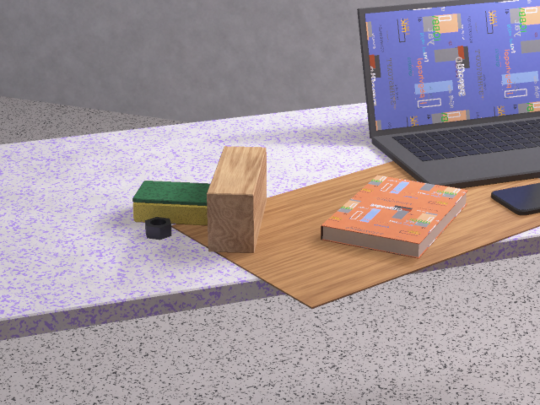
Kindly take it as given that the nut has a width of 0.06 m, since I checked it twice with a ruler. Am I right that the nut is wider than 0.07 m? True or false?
false
